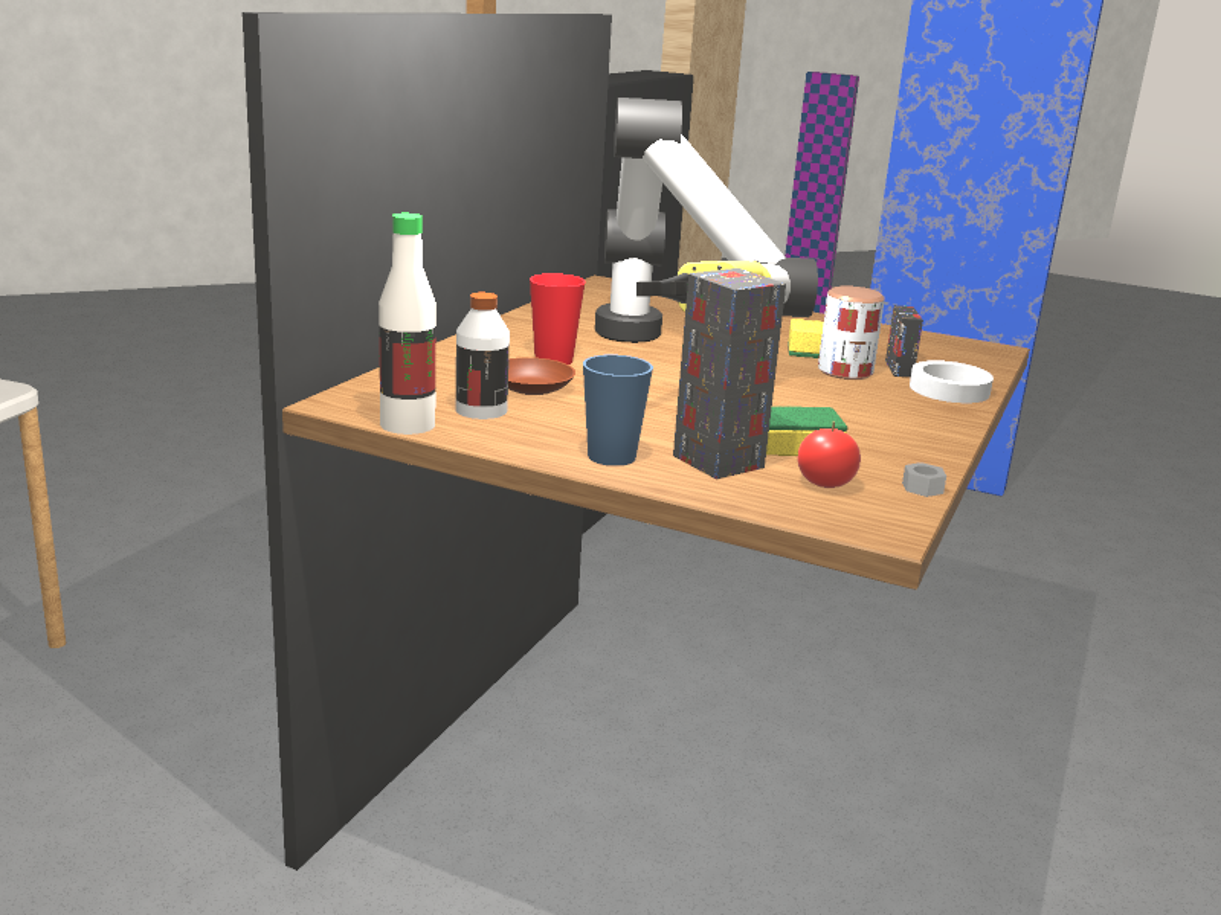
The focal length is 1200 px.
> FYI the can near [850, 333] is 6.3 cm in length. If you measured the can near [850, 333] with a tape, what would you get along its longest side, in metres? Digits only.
0.063
